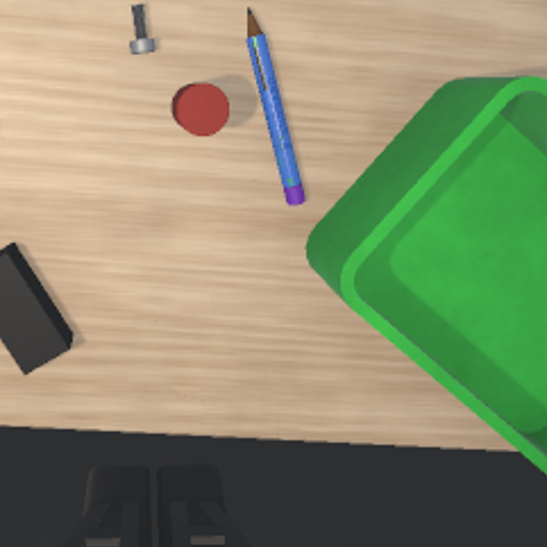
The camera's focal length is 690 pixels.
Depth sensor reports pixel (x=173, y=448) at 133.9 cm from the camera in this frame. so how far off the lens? Using the given value, 133.9 cm.
